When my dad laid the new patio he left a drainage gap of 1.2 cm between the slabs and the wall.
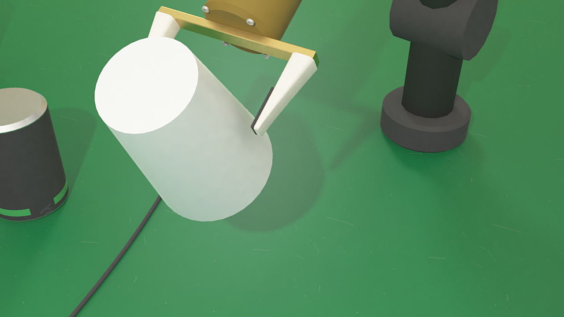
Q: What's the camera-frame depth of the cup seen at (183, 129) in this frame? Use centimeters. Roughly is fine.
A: 34 cm
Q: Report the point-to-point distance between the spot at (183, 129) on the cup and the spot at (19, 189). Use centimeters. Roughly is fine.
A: 30 cm
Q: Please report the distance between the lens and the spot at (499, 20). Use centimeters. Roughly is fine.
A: 98 cm
